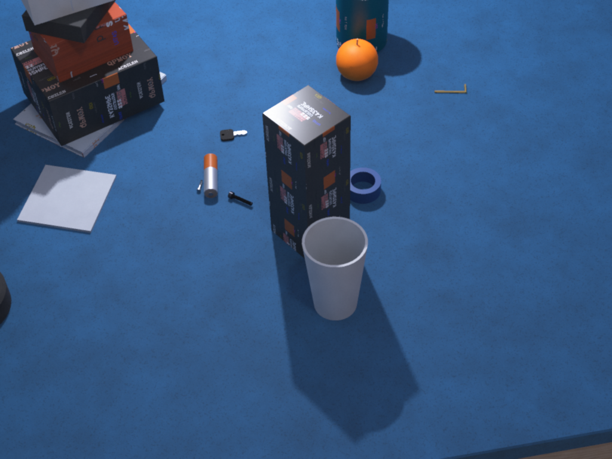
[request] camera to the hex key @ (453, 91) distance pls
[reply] Around 151 cm
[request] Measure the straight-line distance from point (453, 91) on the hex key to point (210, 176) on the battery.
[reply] Around 38 cm
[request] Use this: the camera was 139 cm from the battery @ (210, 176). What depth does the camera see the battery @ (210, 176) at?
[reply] 139 cm
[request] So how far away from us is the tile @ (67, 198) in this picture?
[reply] Around 139 cm
